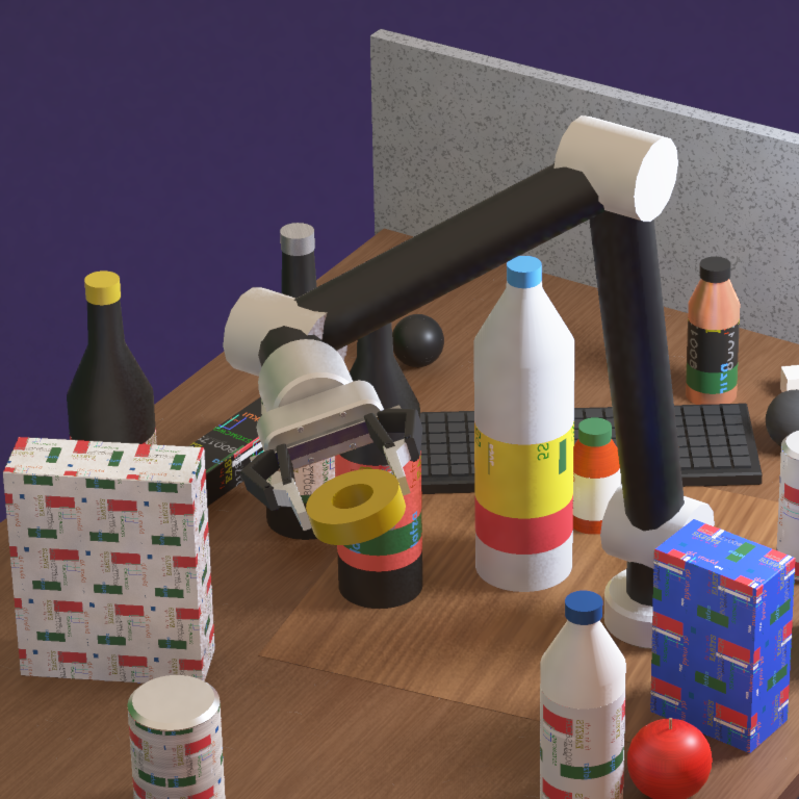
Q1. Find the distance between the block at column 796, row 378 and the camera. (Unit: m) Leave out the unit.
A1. 3.43

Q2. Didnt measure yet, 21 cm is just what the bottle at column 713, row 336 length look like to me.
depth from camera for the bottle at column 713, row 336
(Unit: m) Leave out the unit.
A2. 3.39

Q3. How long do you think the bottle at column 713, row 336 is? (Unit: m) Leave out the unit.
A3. 0.15

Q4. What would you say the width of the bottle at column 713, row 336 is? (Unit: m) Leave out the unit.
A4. 0.05

